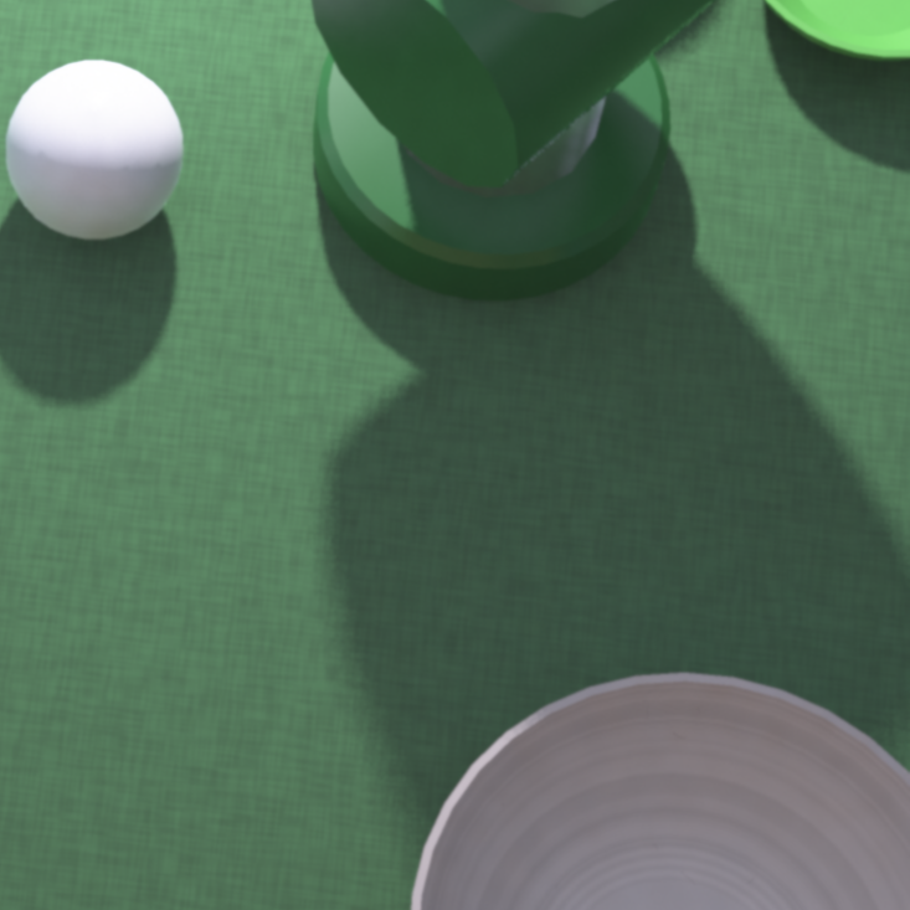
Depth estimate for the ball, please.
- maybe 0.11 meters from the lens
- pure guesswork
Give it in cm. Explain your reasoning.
Real size ≈ 6.5 cm
Edges: (6, 150), (181, 150)
Size in the image = 181 - 6 = 175 px
Focal length ≈ 3450 px
Distance = focal length * real size / size in the image = 3450 * 6.5 / 175 = 128.1 cm
